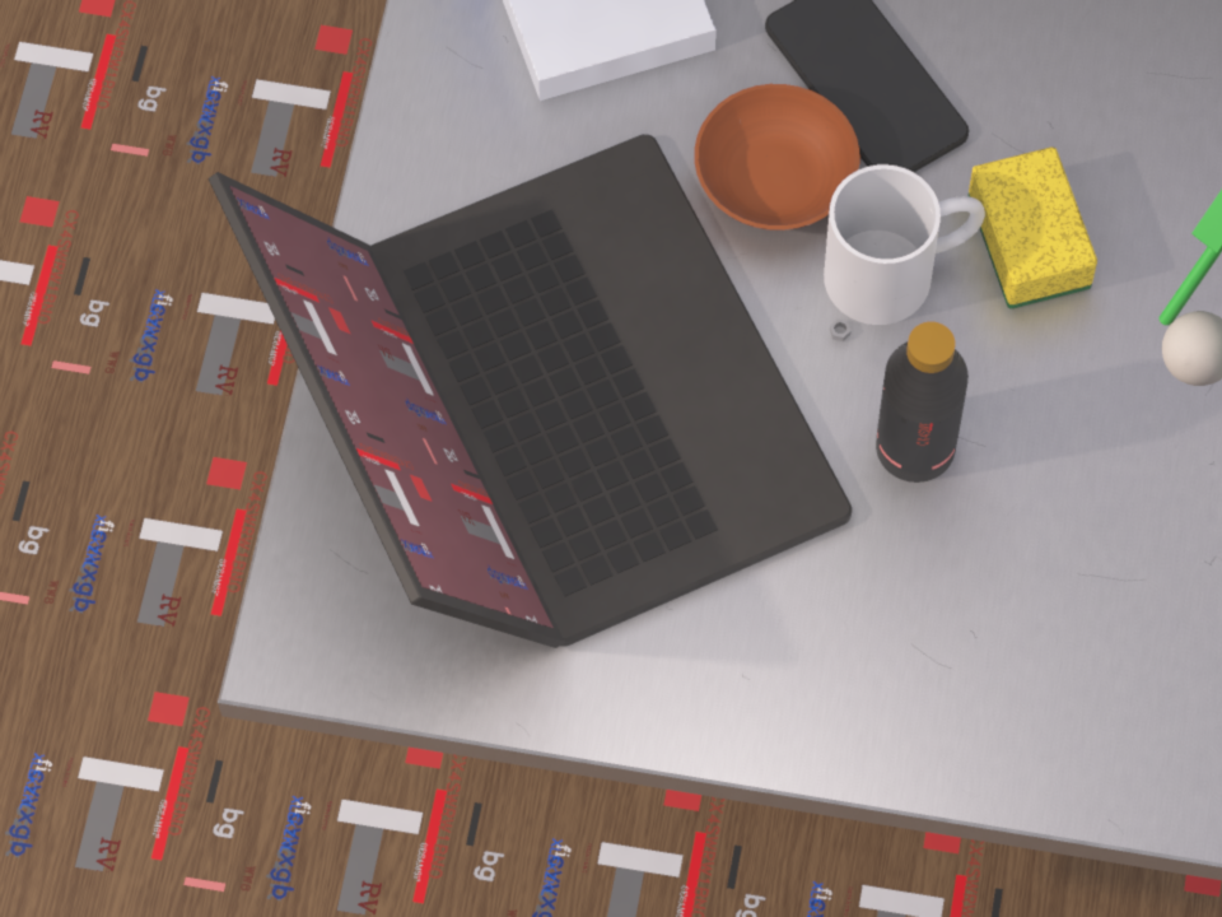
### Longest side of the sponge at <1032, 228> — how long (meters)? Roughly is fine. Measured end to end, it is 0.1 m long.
0.1 m

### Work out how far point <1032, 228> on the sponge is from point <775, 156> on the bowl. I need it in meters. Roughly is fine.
About 0.2 m

